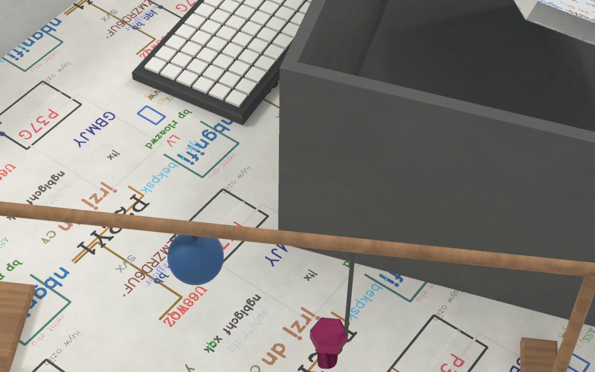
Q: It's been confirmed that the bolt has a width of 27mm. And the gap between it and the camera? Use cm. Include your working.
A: True size = 2.7 cm, as given
Edges: (315, 346), (347, 336)
Apparent size = √((347 − 315)² + (346 − 336)²) = 34 px
Focal length ≈ 1190 px
Distance from the camera = focal length × true size / apparent size = 1190 × 2.7 / 34 = 94.5 cm
